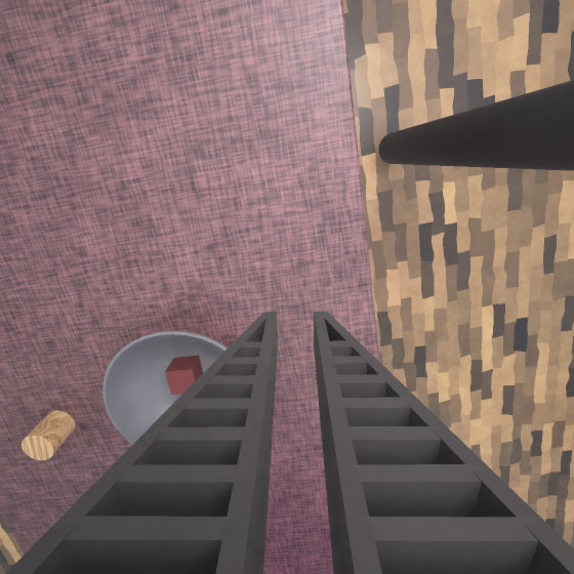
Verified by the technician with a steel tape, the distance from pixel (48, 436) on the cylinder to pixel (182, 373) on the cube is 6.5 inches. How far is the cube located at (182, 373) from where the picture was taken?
13.6 inches.

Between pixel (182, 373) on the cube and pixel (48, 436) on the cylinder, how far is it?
6.5 inches.

